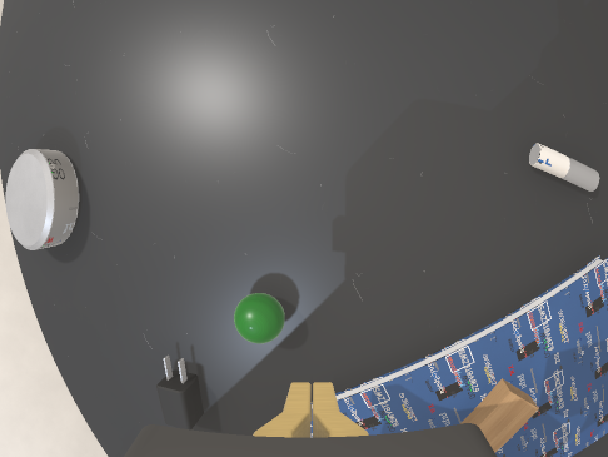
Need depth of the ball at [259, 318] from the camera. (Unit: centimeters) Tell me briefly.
Around 17.2 centimeters.

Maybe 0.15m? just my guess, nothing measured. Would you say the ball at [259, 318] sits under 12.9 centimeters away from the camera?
Nope.

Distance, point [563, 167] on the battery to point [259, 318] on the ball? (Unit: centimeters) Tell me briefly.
I'd say 19.8 centimeters.

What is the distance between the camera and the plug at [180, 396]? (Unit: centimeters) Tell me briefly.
I'd say 19.3 centimeters.

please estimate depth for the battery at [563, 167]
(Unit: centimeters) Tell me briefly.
Depth: 14.5 centimeters.

